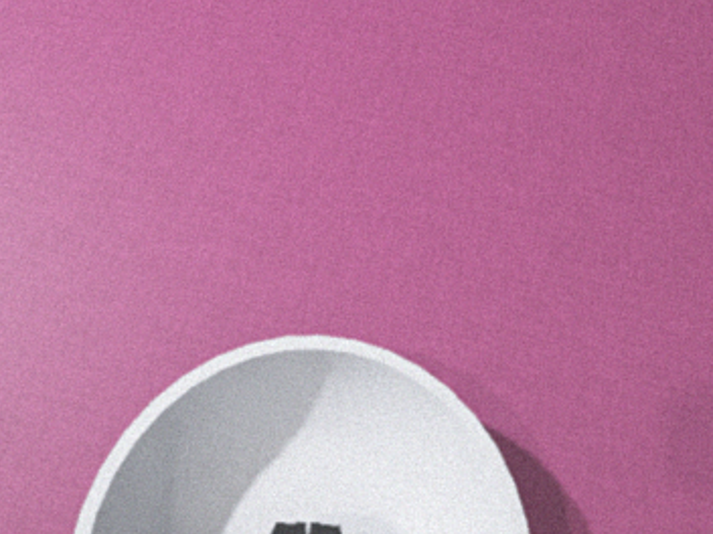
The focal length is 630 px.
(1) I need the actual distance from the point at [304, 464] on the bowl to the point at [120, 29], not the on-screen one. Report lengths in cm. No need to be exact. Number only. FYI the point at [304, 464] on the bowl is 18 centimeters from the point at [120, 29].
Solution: 18
